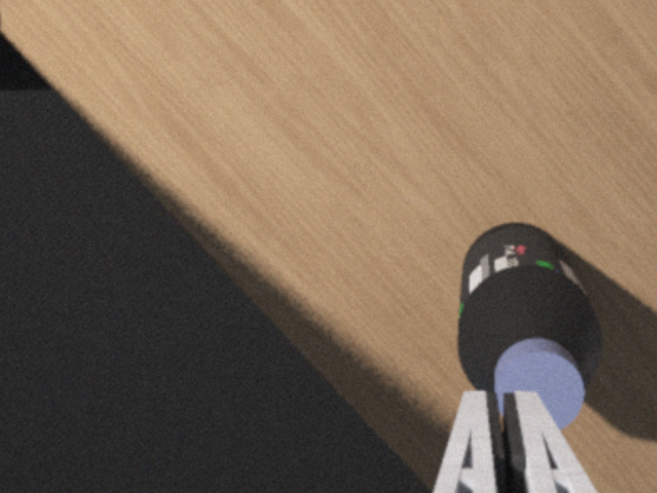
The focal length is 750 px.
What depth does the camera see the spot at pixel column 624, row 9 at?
Approx. 360 mm.
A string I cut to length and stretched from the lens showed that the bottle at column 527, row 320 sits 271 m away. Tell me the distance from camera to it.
271 m can't be right. It looks like about 271 mm.
